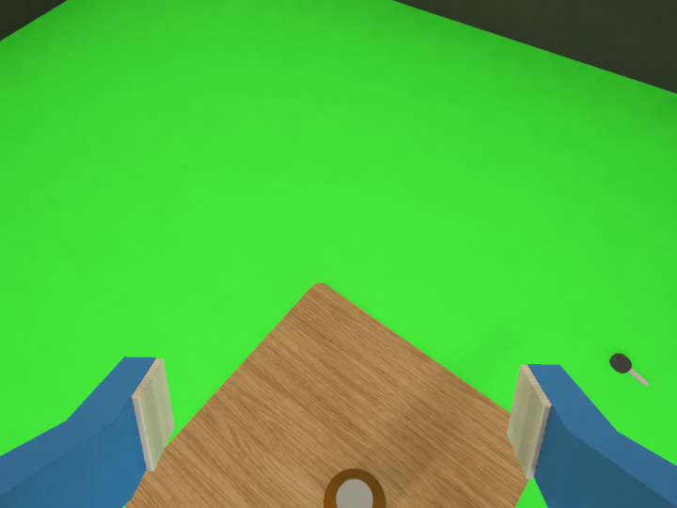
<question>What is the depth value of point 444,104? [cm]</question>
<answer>86.8 centimeters</answer>
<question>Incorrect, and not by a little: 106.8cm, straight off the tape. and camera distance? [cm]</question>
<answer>106.8 centimeters</answer>
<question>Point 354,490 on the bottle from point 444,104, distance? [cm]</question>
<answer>88 centimeters</answer>
